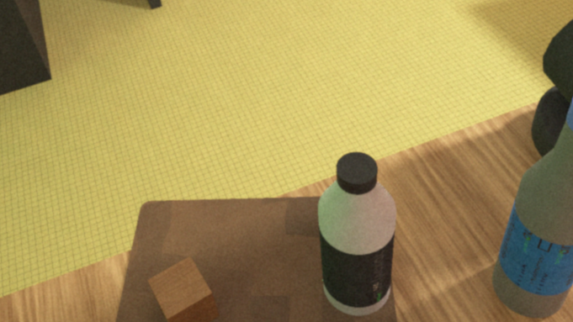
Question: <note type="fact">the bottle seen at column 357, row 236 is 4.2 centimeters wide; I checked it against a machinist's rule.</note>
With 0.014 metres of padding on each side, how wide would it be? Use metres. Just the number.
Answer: 0.07

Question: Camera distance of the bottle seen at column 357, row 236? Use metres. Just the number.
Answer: 0.34

